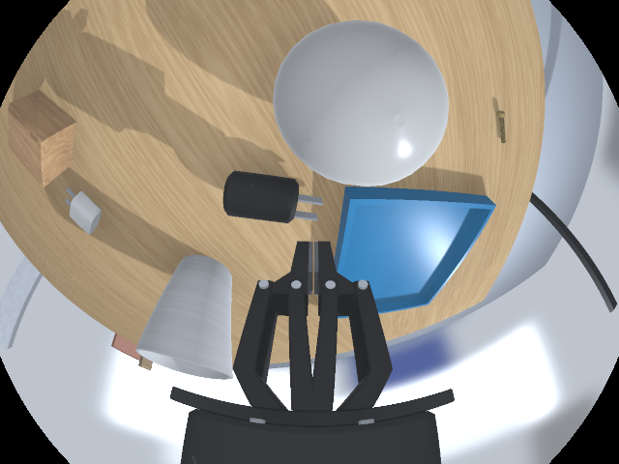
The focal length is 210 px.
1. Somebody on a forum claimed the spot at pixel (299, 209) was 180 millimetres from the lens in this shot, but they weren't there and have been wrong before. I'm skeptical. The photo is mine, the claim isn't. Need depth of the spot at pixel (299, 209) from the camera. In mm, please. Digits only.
157
